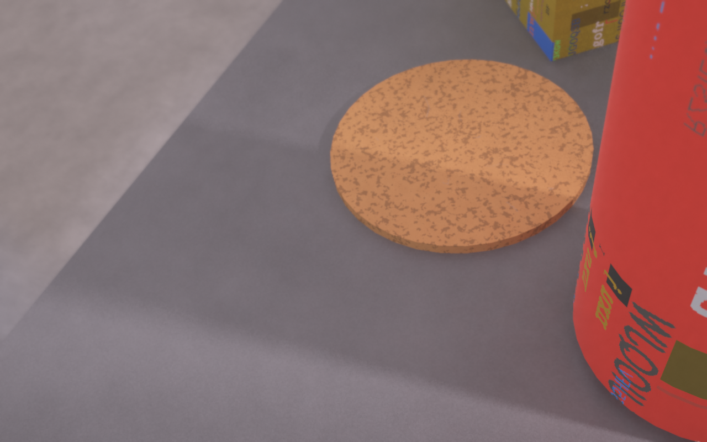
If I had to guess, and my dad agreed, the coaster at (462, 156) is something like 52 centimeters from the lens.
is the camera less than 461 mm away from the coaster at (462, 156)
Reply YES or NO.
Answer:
YES.
